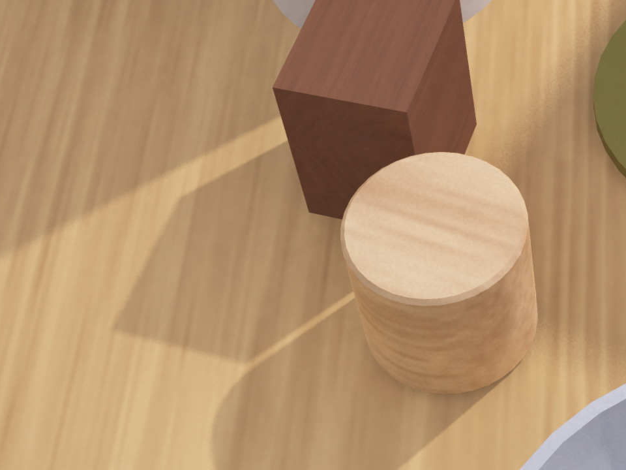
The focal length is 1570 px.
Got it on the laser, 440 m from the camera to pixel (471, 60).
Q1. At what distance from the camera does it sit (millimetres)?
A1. 440 m can't be right. It looks like about 436 millimetres.

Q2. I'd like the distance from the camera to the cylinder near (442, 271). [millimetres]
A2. ~347 millimetres.

